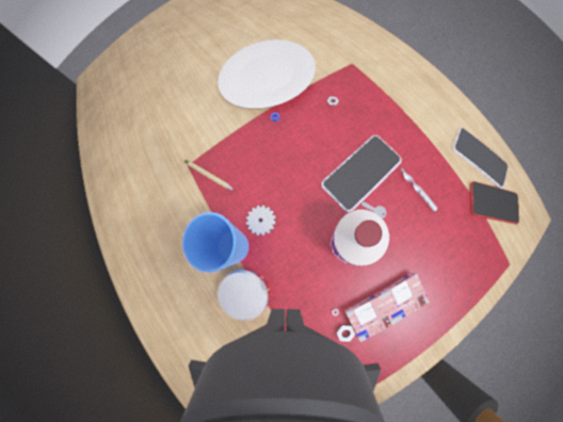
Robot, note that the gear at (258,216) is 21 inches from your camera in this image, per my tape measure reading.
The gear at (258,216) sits 21 inches from the camera.
